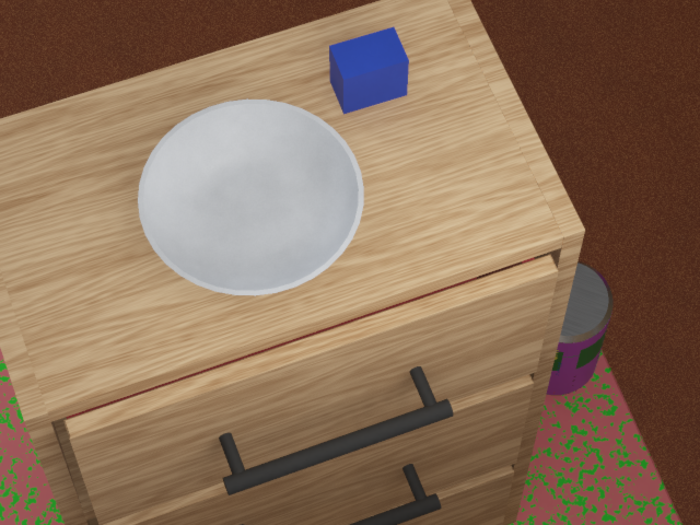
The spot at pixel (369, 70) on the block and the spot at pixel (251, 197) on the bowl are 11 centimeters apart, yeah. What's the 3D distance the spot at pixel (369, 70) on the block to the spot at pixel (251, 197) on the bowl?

11 centimeters

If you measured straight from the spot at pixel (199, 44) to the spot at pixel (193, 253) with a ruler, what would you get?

Approximately 162 centimeters

